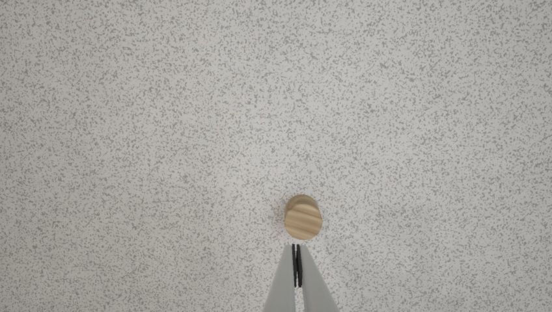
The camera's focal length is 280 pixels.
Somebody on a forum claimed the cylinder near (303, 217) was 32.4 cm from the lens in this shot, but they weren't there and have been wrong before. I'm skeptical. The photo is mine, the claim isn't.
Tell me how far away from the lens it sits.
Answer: 23 cm.
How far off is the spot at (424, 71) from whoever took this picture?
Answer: 23.5 cm.
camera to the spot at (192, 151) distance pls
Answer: 25.5 cm.
